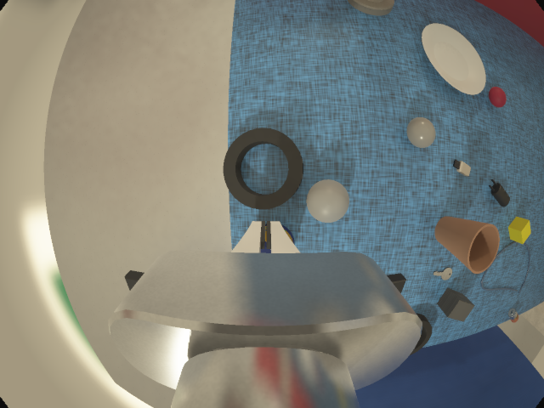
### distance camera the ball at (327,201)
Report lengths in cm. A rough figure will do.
The ball at (327,201) has a depth from the camera of 24 cm.

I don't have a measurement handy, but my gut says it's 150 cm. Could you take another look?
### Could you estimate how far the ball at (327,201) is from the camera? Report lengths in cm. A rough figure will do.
Along the camera's viewing axis, the ball at (327,201) is 24 cm out.

